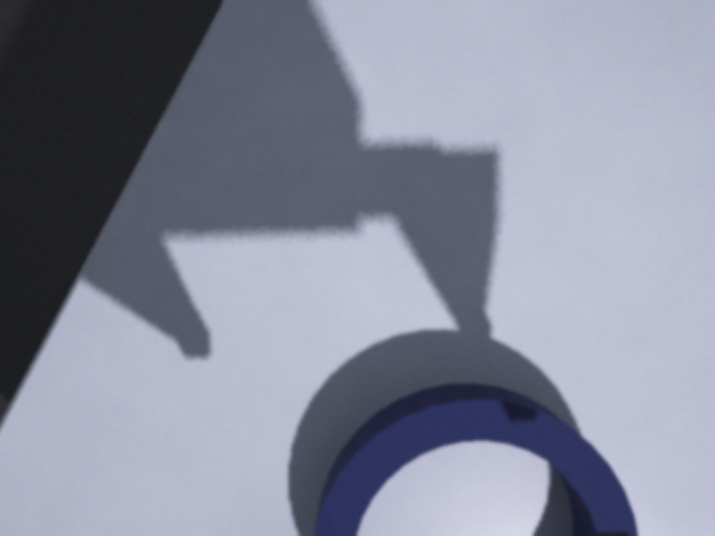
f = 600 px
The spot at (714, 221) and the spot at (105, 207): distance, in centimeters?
Looks like 85 centimetres.
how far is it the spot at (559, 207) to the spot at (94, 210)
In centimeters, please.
82.7 centimetres or so.
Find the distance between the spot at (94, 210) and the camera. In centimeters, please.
Around 89.3 centimetres.
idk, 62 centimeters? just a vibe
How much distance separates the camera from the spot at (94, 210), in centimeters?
It's 89.3 centimetres away.
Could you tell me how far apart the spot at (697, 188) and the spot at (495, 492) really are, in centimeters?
Around 12.6 centimetres, point to point.
